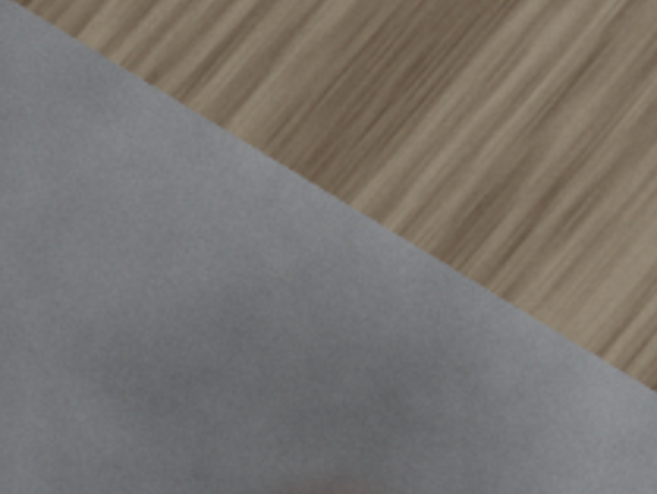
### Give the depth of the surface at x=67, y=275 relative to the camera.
Approx. 26.3 cm

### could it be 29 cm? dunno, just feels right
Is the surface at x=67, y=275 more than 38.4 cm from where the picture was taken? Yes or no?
No

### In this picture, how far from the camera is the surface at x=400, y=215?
Approx. 26.1 cm

